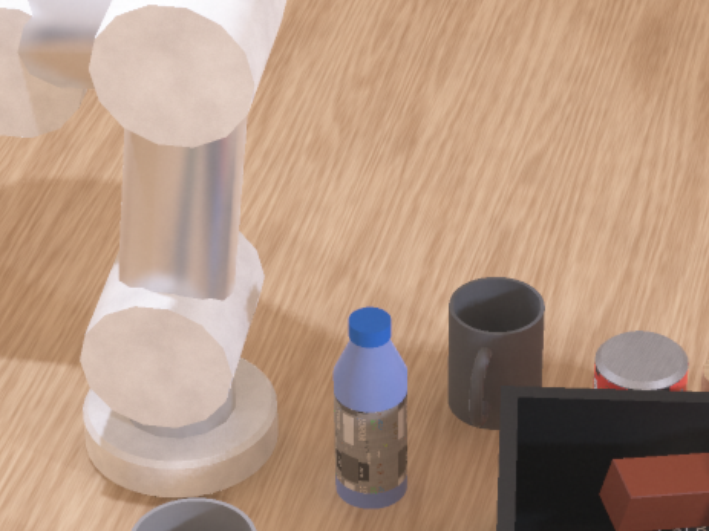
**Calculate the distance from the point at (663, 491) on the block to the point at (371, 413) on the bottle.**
Just about 0.22 m.

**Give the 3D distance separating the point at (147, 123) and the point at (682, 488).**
roughly 0.43 m

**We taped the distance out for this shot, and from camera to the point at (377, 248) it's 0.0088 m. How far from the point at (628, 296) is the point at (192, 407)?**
Around 0.41 m.

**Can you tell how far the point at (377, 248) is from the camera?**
0.0088 m can't be right. It looks like about 2.18 m.

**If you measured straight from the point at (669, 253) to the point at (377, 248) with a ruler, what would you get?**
Just about 0.24 m.

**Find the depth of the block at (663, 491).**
About 1.77 m.

